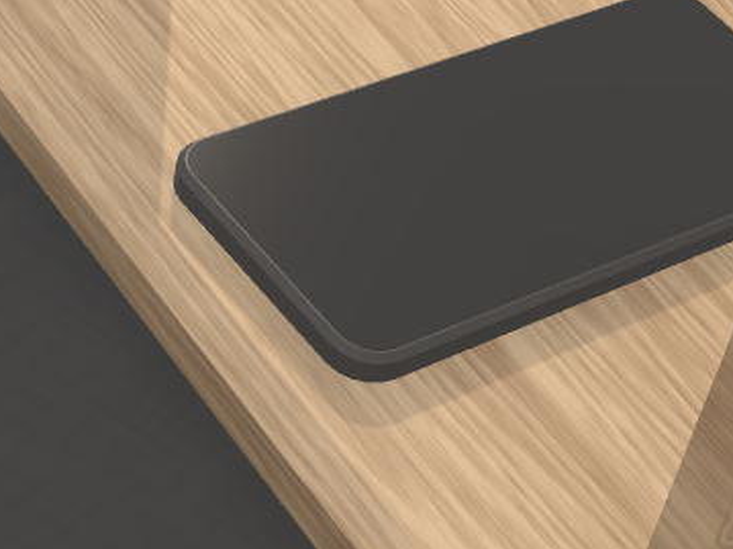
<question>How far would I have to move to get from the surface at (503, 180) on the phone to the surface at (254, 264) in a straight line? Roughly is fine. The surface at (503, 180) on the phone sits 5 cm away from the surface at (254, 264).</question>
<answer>5 cm</answer>
